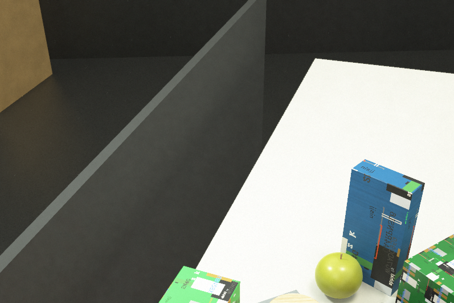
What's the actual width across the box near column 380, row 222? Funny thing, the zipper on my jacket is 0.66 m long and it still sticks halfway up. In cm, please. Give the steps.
Distance from the camera ≈ 90.4 cm
Edge pixels: (344, 220), (412, 235)
Apparent size = √((412 - 344)² + (235 - 220)²) = 70 px
Focal length ≈ 600 px
Actual size = distance from the camera × apparent size / focal length = 90.4 × 70 / 600 = 10.5 cm
